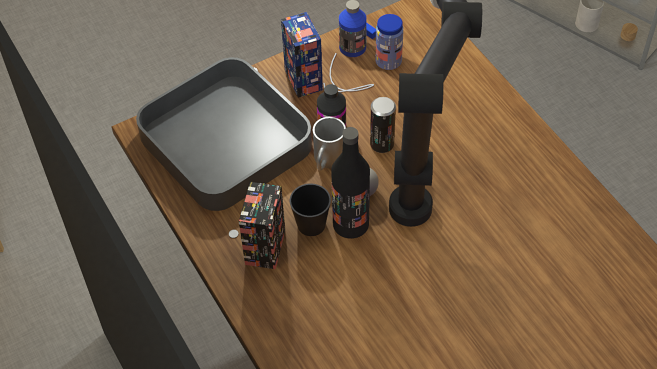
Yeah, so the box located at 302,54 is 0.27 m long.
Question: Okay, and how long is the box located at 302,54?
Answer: 0.27 m

